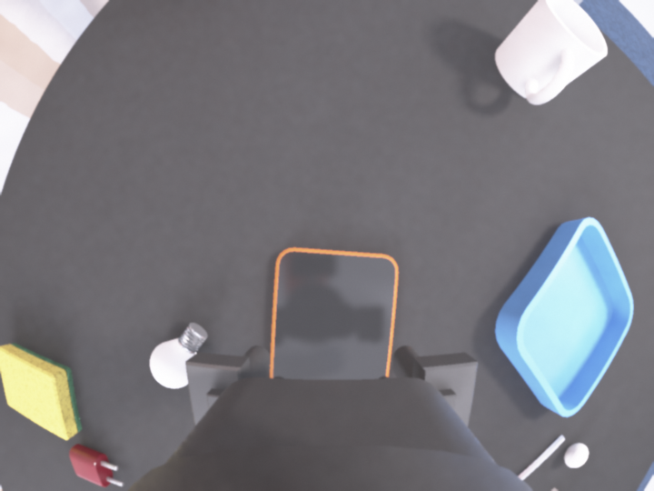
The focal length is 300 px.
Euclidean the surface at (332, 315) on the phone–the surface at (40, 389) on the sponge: 0.254 m
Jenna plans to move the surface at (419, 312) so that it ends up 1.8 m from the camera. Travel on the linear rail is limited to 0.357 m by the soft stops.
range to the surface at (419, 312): 0.185 m
